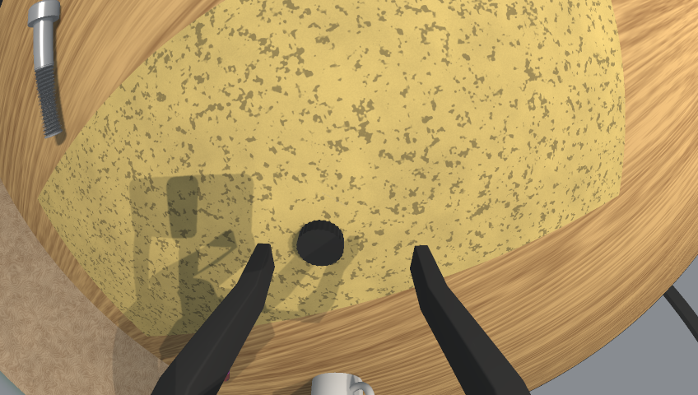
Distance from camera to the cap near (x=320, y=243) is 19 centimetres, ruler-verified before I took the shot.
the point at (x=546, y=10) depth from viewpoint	12 centimetres
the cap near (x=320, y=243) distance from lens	19 centimetres
